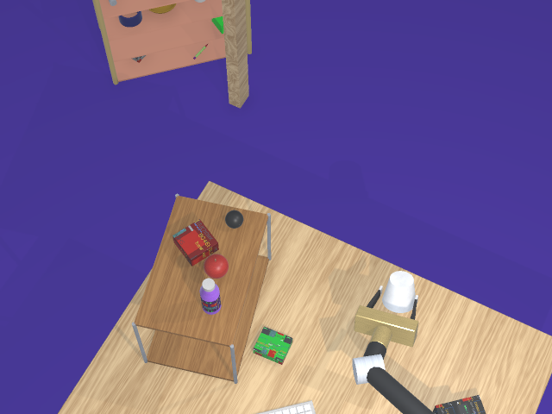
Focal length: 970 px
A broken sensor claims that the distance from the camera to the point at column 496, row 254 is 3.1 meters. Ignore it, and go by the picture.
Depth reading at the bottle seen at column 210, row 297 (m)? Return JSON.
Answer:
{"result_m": 2.3}
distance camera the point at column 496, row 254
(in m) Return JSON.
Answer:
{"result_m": 3.68}
